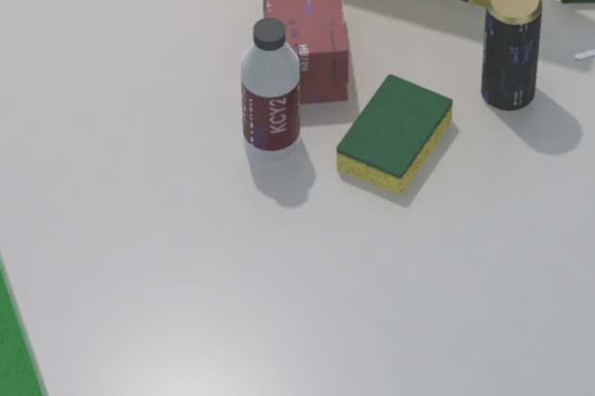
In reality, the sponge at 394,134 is 8 centimeters wide.
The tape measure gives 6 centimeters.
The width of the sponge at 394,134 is 6 centimeters.
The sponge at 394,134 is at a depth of 217 centimeters.
